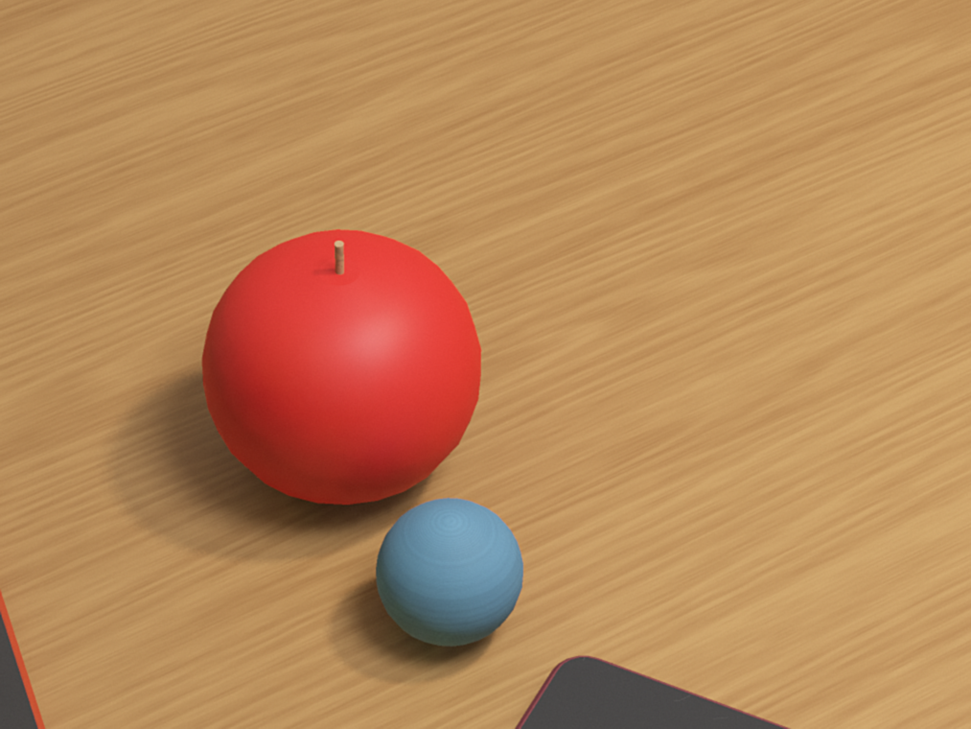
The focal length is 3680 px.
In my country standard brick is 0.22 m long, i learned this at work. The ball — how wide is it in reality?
0.039 m

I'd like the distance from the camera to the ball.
0.973 m

